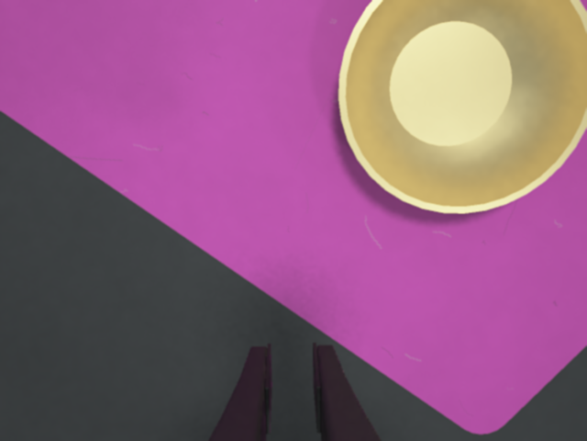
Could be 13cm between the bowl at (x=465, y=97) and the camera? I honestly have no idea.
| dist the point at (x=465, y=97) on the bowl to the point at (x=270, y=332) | 17cm |
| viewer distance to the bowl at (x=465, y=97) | 27cm |
